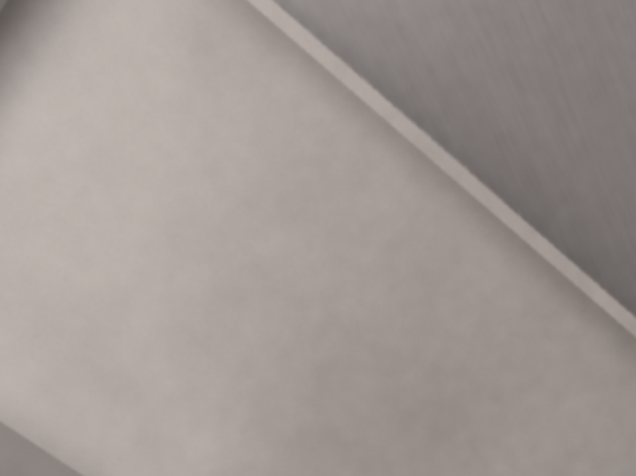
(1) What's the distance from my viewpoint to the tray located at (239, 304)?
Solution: That's 9.8 in.
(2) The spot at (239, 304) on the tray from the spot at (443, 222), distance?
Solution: approx 2.8 in
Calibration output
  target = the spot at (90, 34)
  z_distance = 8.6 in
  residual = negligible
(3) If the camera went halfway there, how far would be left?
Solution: It works out to 4.3 in.
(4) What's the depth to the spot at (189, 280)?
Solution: 9.6 in from the camera.
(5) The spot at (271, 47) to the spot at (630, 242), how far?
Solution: Straight line: 5.2 in.
